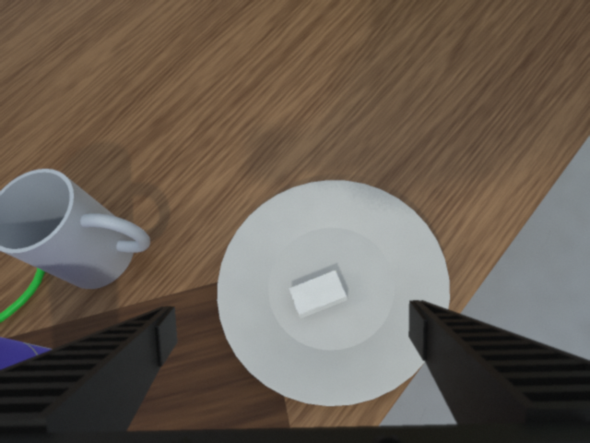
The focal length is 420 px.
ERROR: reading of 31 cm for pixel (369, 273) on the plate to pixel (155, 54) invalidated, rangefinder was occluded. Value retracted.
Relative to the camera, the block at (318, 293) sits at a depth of 32 cm.
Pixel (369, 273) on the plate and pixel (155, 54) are 36 cm apart.
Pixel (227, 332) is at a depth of 31 cm.
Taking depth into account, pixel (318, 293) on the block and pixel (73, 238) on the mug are 18 cm apart.
